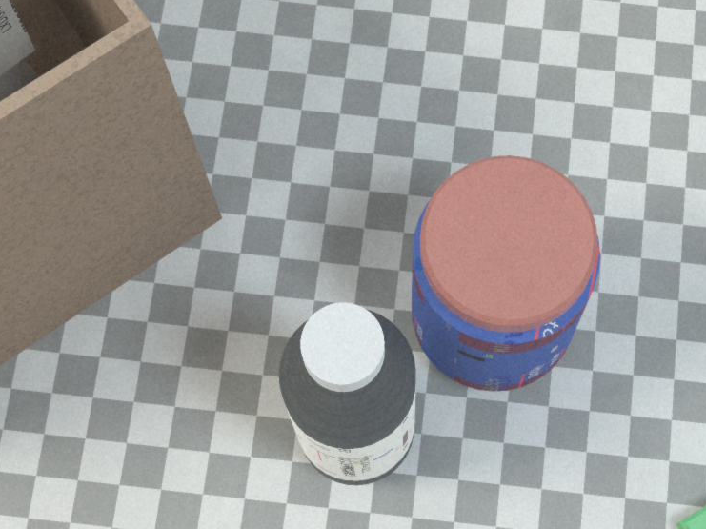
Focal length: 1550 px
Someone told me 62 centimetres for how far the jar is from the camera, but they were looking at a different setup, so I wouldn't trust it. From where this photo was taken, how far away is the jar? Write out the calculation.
Physical span ≈ 7.6 cm
Edges: (412, 273), (597, 273)
Apparent span = 597 - 412 = 185 px
Depth = focal length * physical span / apparent span = 1550 * 7.6 / 185 = 63.7 cm
